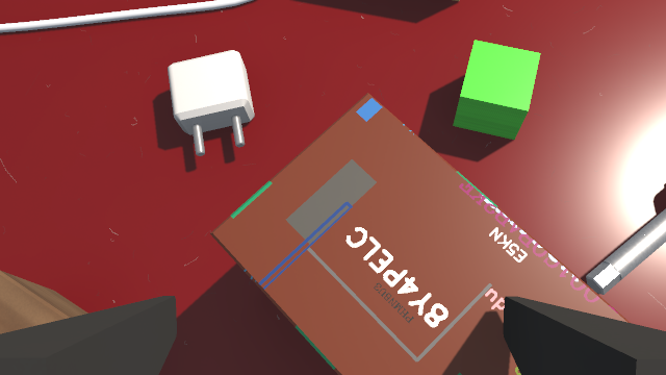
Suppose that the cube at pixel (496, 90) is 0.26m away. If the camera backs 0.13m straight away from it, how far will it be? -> 0.39m
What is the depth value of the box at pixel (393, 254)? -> approximately 0.183m
